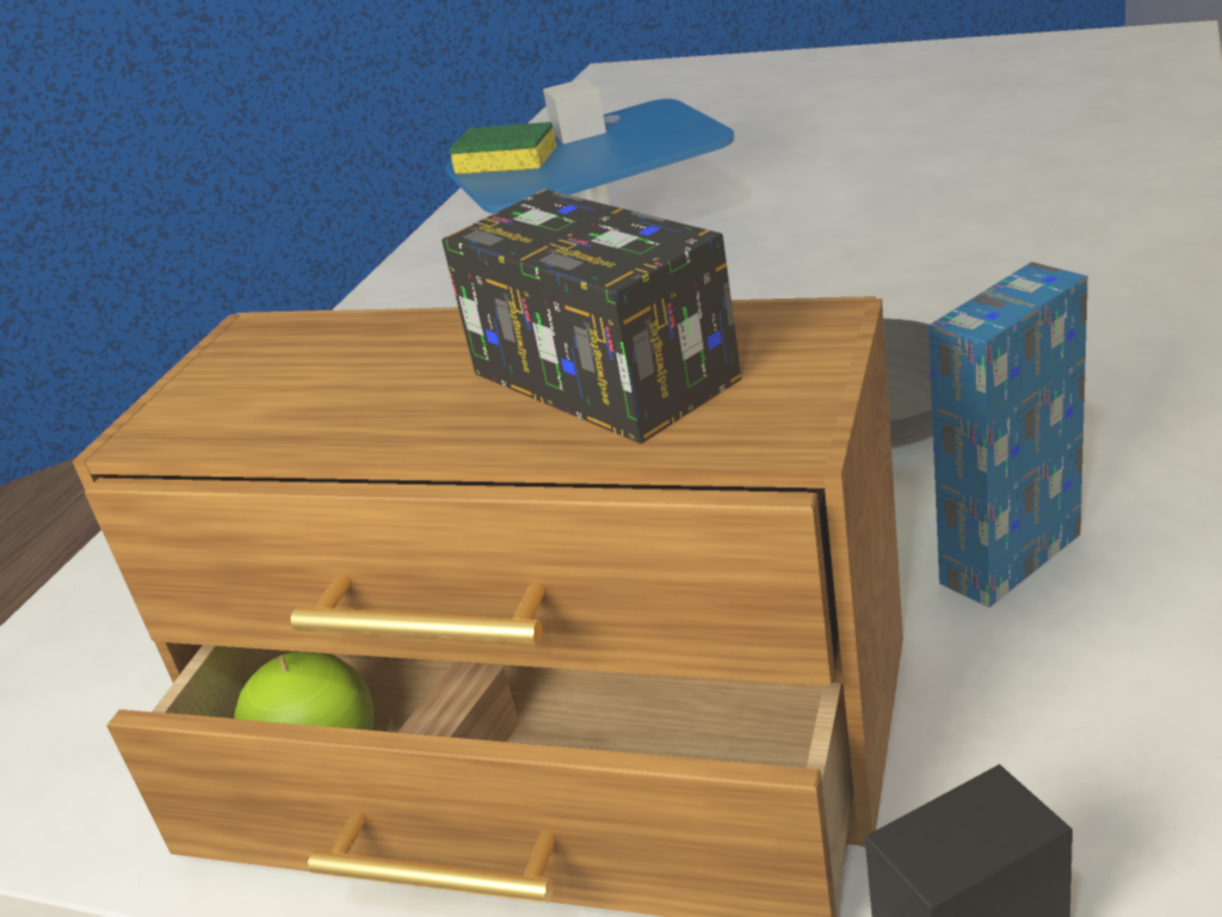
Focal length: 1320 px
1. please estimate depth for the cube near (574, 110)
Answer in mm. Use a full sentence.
The distance between the lens and the cube near (574, 110) is 1266 millimeters.
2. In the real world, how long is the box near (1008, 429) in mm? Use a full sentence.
The longest visible dimension of the box near (1008, 429) is 192 millimeters.
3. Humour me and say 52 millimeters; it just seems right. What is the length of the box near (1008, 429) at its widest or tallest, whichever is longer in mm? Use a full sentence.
The span of the box near (1008, 429) along its longest direction is 192 millimeters.
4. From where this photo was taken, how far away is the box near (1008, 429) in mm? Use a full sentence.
Along the camera's viewing axis, the box near (1008, 429) is 736 millimeters out.
